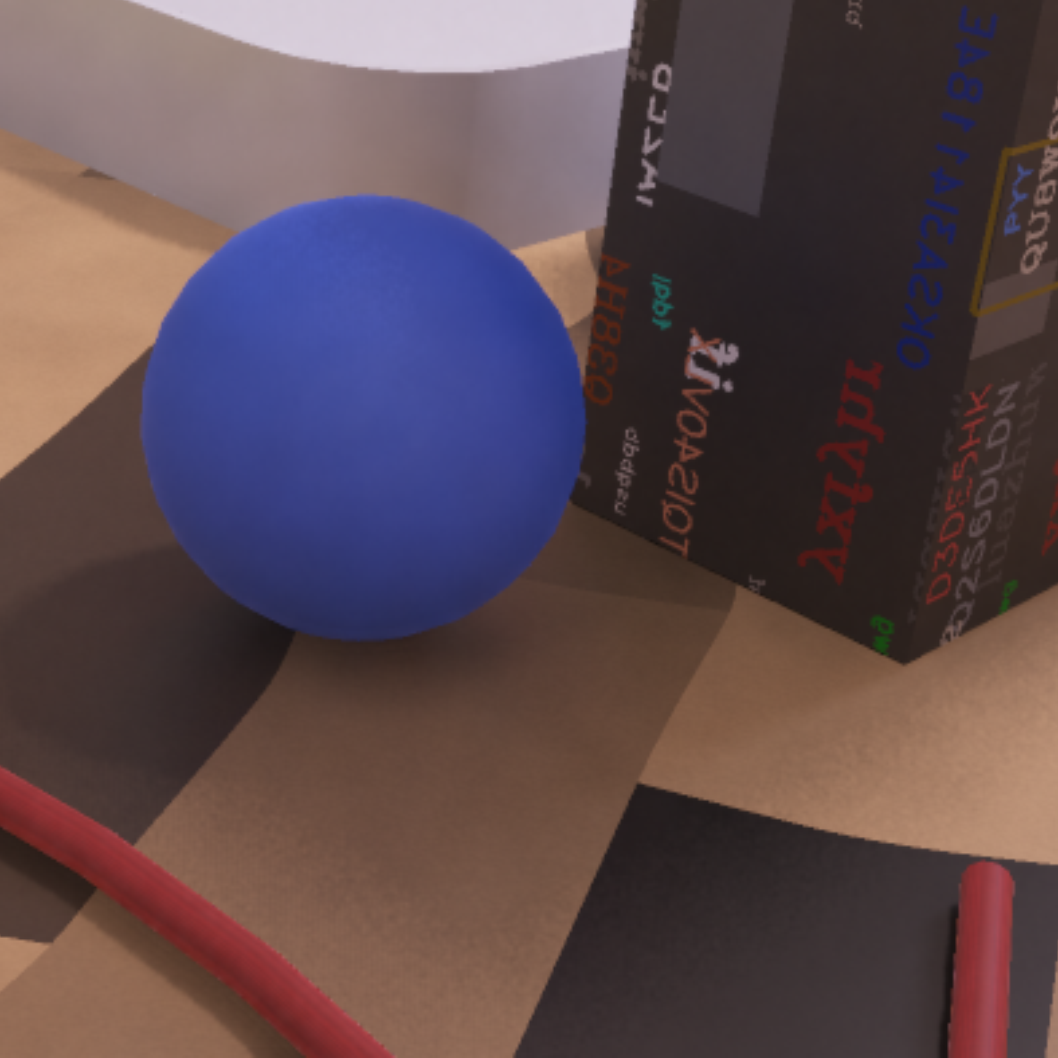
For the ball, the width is 5.5 cm.
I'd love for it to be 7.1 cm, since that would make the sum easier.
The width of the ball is 5.5 cm.
